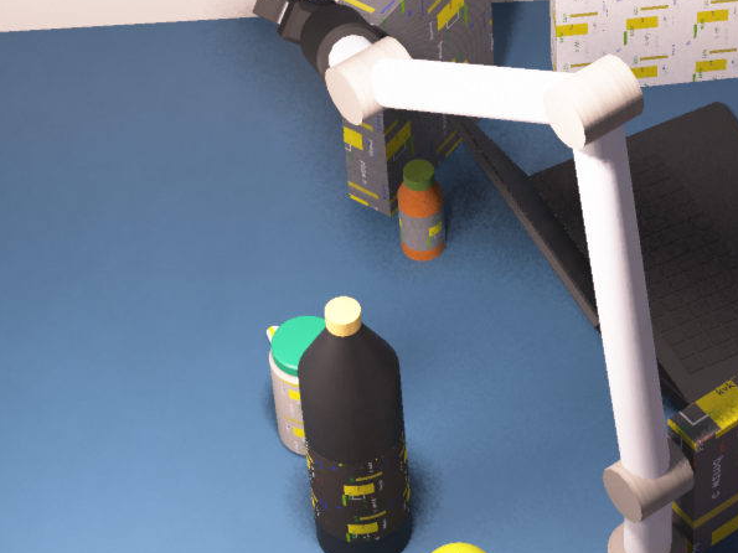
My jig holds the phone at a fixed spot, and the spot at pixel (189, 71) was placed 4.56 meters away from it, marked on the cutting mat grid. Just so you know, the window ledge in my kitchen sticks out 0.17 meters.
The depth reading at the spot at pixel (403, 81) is 3.59 meters.
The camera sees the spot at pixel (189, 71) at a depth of 4.56 meters.
